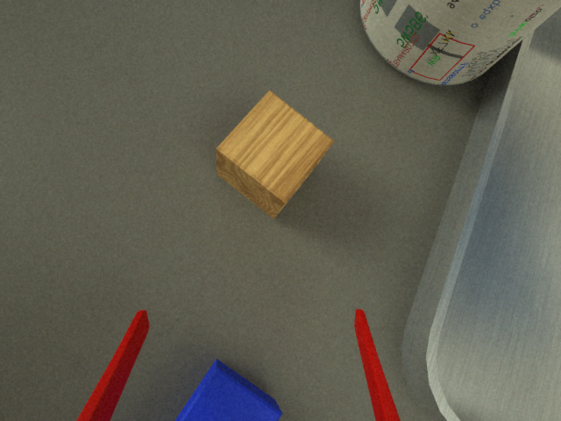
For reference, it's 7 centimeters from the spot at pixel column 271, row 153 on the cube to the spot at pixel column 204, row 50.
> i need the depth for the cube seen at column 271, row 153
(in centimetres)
Approx. 13 centimetres.
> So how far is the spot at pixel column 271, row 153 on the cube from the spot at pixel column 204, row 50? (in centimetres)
7 centimetres.
